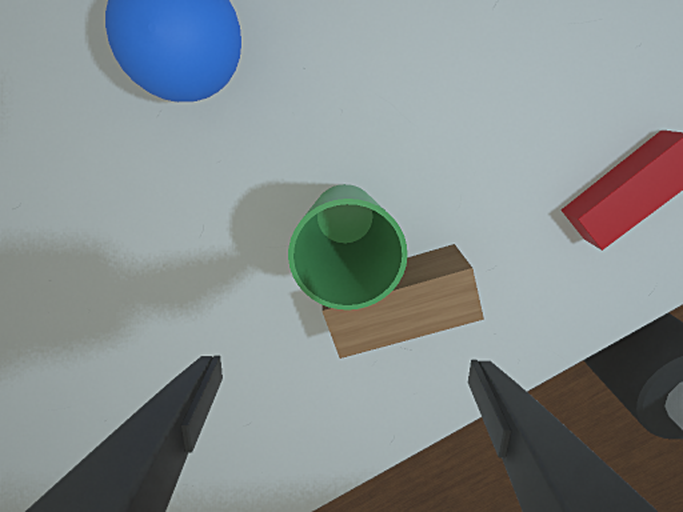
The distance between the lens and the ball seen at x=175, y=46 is 21.3 centimetres.
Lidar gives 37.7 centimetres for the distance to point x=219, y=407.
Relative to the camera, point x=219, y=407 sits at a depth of 37.7 centimetres.
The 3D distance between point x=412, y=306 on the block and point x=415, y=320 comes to 1.2 centimetres.
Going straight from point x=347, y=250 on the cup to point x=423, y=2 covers 16.5 centimetres.
